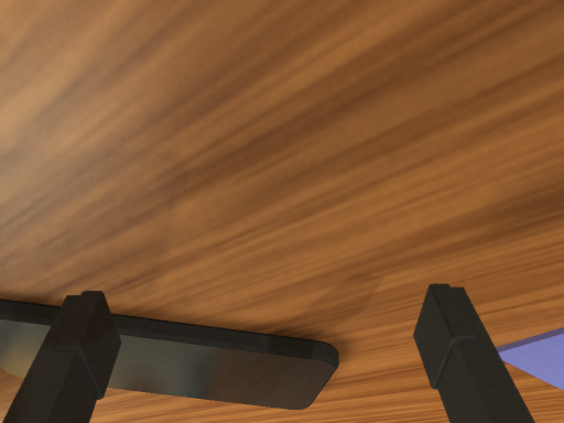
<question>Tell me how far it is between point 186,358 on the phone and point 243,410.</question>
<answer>About 4.2 inches</answer>
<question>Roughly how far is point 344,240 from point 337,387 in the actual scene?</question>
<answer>About 5 inches</answer>
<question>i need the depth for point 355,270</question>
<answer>About 5.2 inches</answer>
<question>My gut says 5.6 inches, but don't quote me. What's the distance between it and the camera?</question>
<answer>About 5.2 inches</answer>
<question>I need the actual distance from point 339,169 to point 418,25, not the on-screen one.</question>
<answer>About 1.4 inches</answer>
